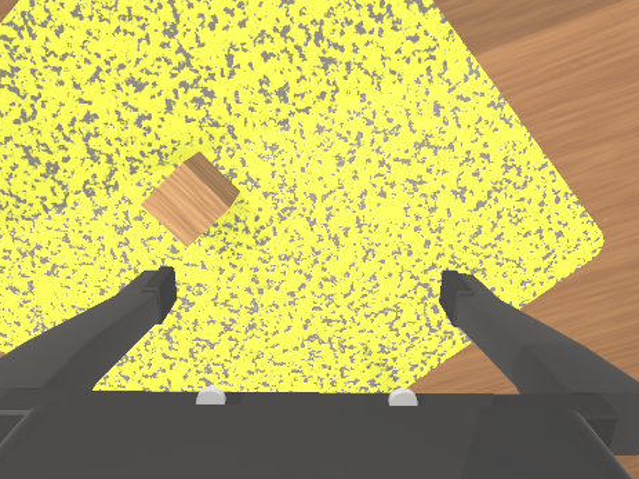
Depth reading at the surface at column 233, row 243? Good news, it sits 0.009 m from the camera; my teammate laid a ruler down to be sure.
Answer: Roughly 0.289 m. The 0.009 m figure must have the wrong number or unit.
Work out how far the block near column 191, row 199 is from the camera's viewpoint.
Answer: 0.238 m
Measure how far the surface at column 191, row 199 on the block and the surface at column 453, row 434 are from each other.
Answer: 0.204 m
